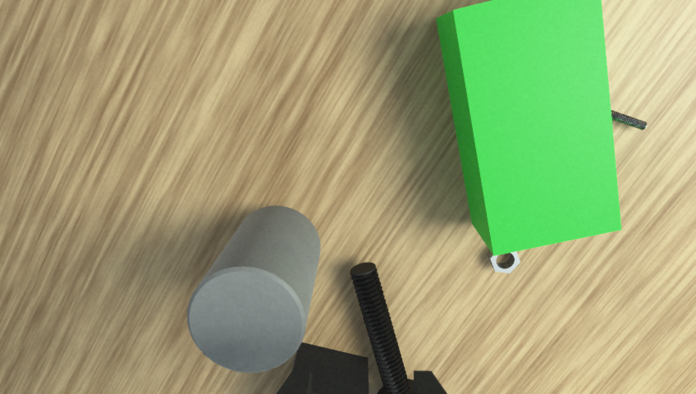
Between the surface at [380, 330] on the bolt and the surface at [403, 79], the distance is 89 mm.
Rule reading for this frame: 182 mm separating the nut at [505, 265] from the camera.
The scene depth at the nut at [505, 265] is 182 mm.
